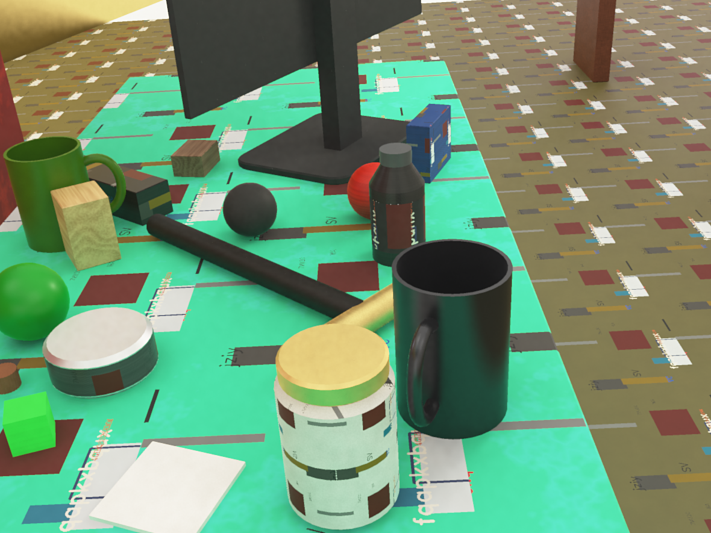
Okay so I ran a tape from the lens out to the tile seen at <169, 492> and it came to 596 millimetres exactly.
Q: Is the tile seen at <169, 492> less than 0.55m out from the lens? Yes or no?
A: No
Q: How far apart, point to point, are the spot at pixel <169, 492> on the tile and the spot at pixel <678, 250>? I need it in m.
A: 2.045
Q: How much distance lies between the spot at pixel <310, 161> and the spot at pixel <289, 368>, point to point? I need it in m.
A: 0.664
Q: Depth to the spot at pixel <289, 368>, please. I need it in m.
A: 0.518
